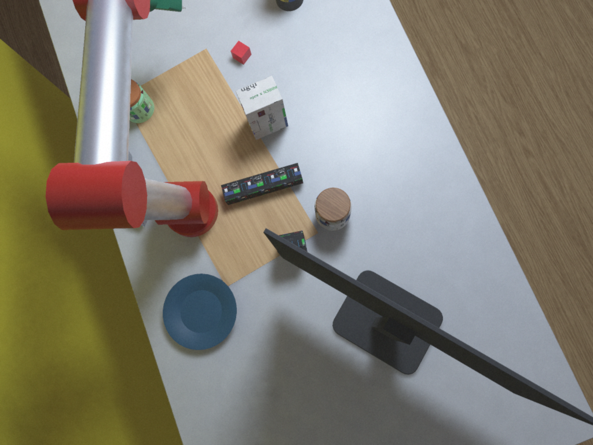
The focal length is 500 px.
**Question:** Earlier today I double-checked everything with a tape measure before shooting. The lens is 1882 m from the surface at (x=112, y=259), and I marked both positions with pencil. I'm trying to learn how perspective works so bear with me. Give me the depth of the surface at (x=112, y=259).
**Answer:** 1882 m can't be right. It looks like about 1882 millimeters.

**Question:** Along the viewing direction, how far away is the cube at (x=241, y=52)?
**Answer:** About 1300 millimeters.

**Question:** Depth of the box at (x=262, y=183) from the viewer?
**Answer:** About 1222 millimeters.

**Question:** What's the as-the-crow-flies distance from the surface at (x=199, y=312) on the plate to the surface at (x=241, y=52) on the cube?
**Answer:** My estimate is 667 millimeters.

